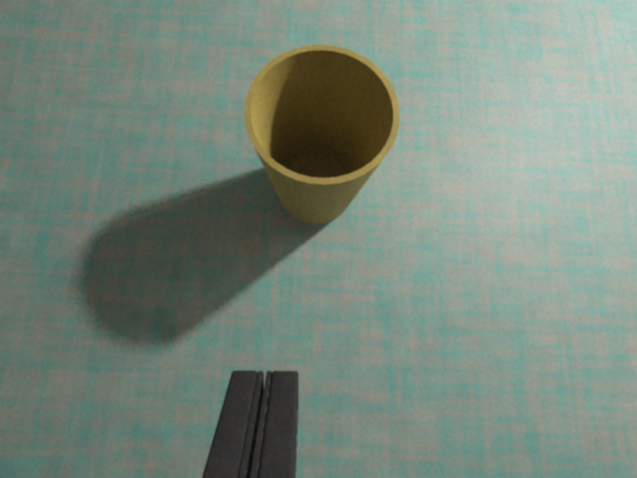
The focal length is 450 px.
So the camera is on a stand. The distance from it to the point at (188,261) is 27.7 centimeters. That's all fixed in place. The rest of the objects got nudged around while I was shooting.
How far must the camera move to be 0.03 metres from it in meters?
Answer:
0.247
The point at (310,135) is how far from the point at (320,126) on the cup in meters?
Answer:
0.011
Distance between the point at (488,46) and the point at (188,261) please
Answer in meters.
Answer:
0.261
